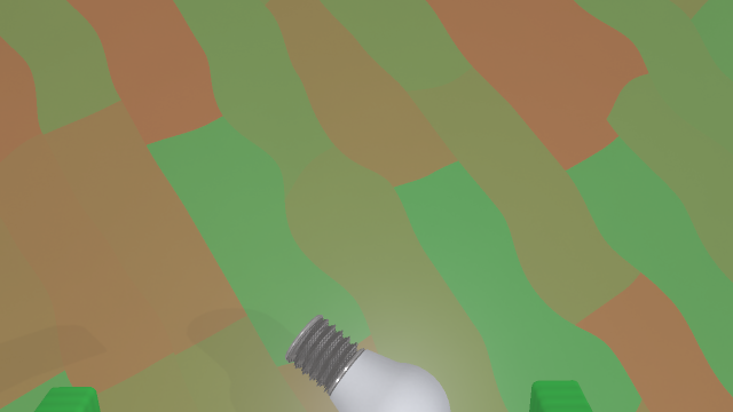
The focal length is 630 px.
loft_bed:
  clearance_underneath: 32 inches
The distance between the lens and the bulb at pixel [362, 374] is 7 inches.
